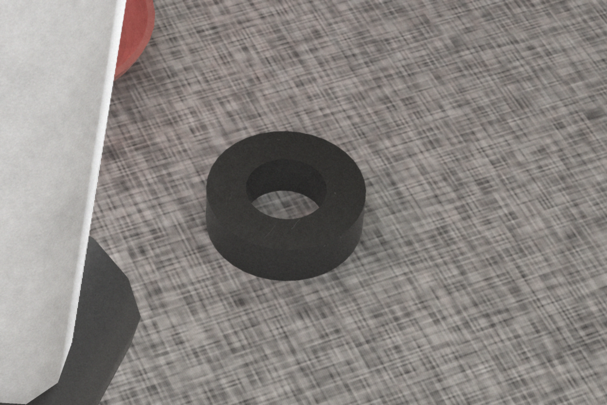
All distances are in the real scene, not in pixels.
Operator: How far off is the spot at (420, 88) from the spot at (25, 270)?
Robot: 0.354 metres or so.
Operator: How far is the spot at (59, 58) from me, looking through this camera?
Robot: 0.393 metres.
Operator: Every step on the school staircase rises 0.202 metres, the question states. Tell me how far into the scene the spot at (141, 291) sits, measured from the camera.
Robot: Close to 0.696 metres.
